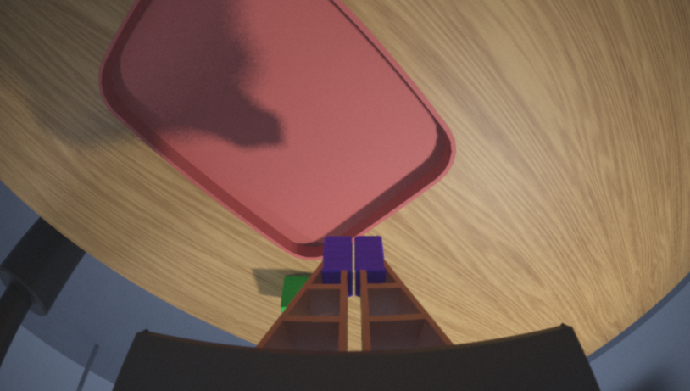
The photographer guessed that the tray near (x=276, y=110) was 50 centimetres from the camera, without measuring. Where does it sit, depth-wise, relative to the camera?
13.6 centimetres
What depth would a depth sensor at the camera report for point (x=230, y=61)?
12.1 centimetres
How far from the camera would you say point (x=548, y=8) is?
10.7 centimetres
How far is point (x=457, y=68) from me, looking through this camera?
12.8 centimetres
